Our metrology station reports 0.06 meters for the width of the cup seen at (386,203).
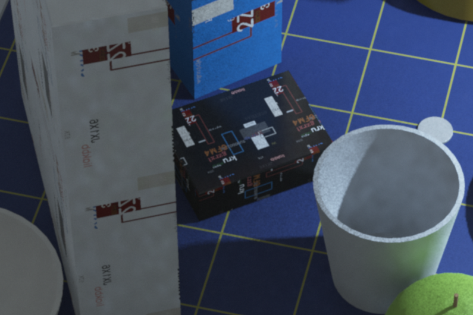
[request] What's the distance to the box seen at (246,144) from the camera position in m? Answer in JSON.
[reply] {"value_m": 1.01}
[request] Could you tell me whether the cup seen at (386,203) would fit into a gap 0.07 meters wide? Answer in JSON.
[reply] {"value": true}
